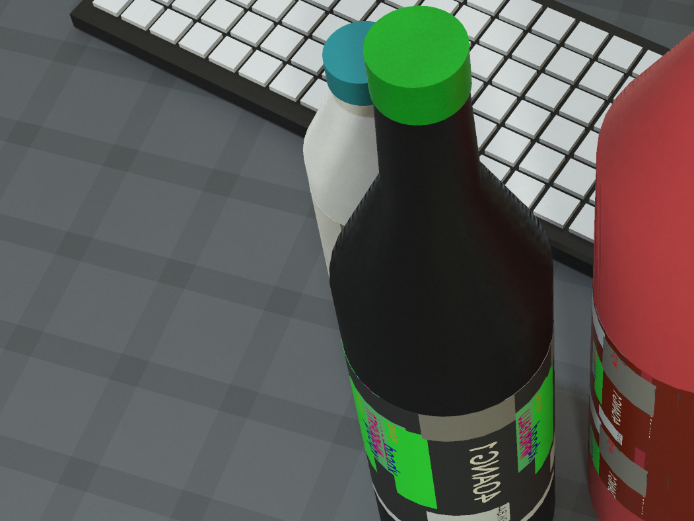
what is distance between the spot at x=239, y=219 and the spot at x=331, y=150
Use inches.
The distance from the spot at x=239, y=219 to the spot at x=331, y=150 is 6.9 inches.
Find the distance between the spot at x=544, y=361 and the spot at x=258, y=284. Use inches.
The direct distance between the spot at x=544, y=361 and the spot at x=258, y=284 works out to 9.3 inches.
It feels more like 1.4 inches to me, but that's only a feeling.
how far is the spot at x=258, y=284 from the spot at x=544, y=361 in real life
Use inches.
The straight-line distance between the spot at x=544, y=361 and the spot at x=258, y=284 is 9.3 inches.
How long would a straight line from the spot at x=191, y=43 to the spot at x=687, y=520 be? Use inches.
The vector from the spot at x=191, y=43 to the spot at x=687, y=520 has a length of 14.3 inches.
